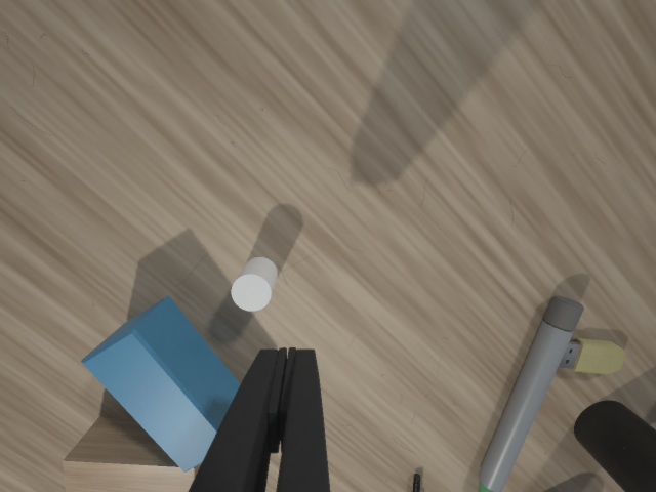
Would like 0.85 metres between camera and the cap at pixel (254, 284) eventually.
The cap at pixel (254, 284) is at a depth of 0.141 metres.
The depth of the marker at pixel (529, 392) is 0.175 metres.
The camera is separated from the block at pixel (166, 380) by 0.139 metres.
